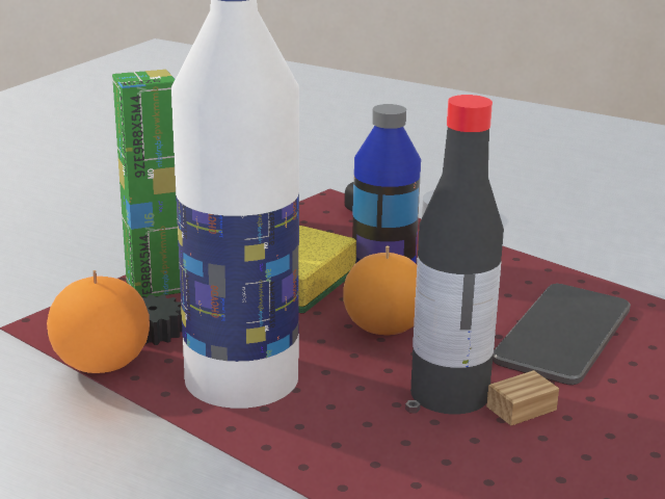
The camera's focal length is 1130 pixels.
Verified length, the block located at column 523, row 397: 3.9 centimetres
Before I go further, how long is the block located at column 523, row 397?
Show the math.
True size = 3.9 cm (given)
Answer: 3.9 cm
